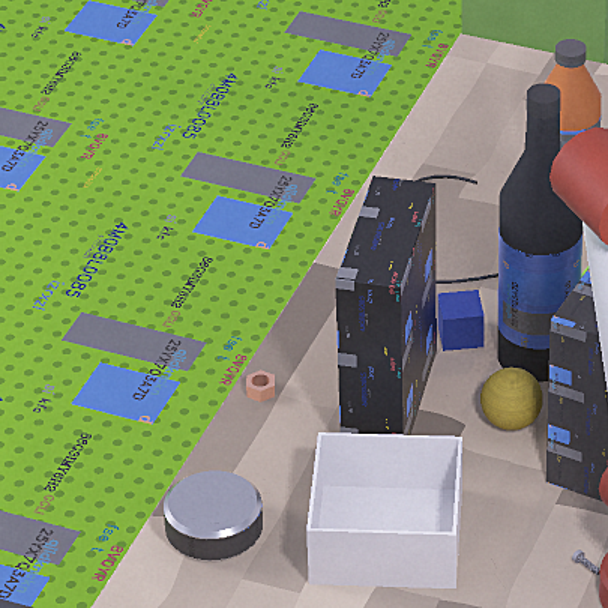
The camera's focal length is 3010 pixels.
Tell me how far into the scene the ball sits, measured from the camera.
269 centimetres

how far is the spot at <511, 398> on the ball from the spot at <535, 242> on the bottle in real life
14 centimetres

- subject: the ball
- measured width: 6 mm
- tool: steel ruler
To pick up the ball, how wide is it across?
6 mm can't be right. It looks like about 6 centimetres.

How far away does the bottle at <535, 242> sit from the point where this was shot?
268 centimetres

